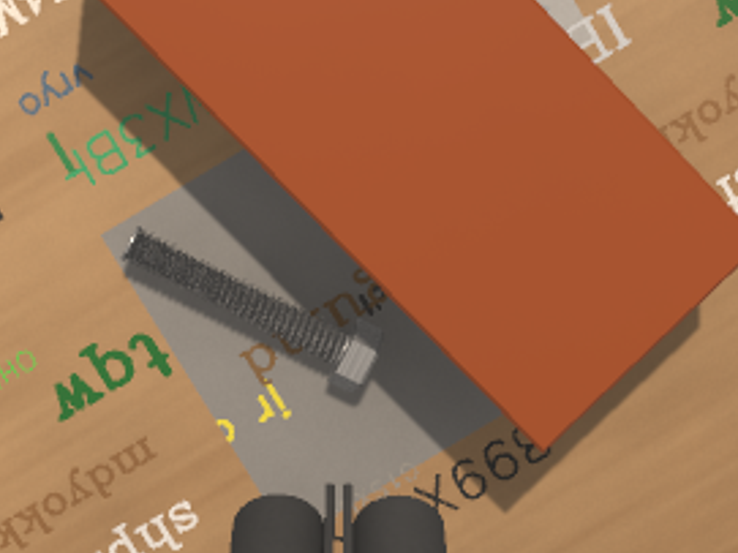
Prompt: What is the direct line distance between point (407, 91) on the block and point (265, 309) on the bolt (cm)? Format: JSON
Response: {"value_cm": 5.8}

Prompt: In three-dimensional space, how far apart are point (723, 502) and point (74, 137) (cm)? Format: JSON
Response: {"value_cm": 15.4}

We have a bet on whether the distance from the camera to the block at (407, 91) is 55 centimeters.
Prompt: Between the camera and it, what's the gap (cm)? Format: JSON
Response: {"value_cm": 23.2}

